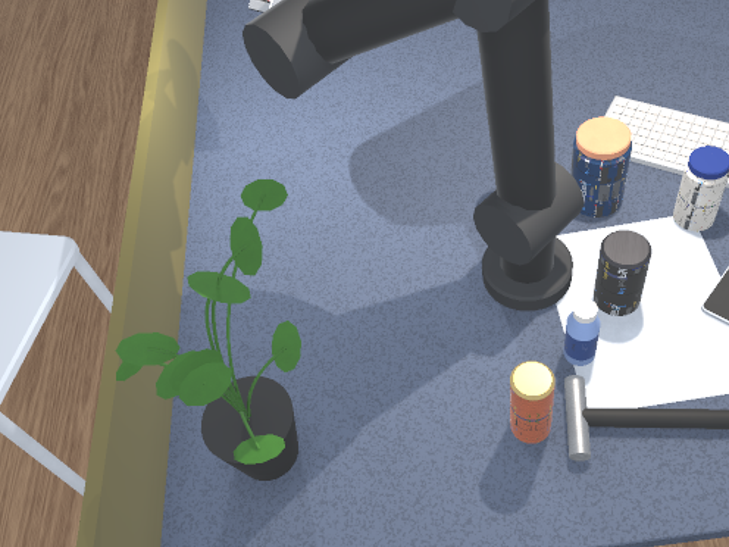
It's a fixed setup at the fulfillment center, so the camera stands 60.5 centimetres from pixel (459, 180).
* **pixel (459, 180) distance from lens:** 60.5 centimetres
